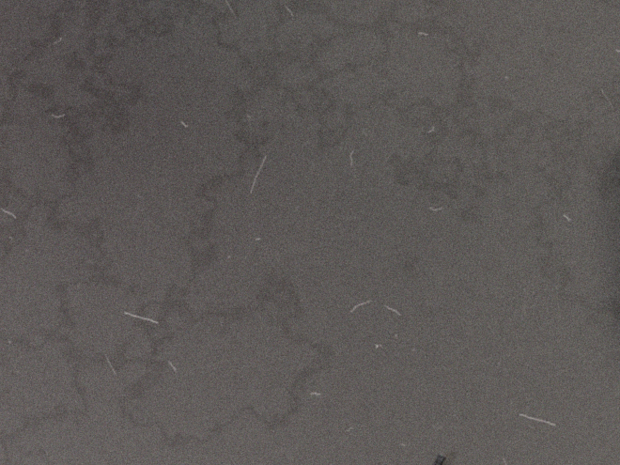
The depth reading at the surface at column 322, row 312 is 33 inches.
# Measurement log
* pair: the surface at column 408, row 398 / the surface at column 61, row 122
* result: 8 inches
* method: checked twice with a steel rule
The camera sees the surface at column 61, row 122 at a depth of 34 inches.
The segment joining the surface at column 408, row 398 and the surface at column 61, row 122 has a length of 8 inches.
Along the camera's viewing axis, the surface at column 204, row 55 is 35 inches out.
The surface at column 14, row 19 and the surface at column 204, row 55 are 4 inches apart.
